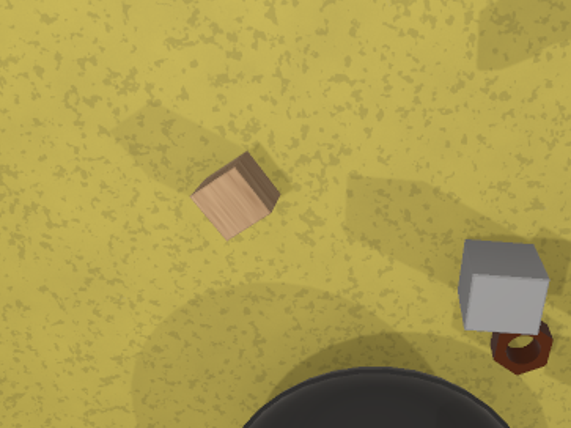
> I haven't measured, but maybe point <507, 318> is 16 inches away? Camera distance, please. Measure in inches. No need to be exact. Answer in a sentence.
It's about 12 inches away.
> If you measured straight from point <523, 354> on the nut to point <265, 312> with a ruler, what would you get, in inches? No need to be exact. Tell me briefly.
Around 6 inches, point to point.
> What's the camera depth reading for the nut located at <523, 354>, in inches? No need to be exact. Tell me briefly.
14 inches.
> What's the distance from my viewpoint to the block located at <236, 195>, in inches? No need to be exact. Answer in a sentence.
That's 13 inches.
